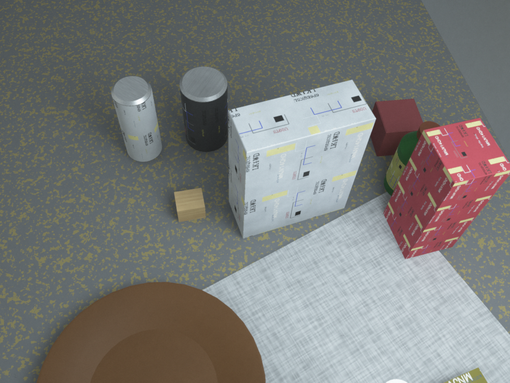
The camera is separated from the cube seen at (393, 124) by 78 cm.
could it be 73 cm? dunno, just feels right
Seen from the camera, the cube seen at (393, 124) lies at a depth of 78 cm.
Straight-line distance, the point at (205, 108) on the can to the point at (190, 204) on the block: 13 cm.
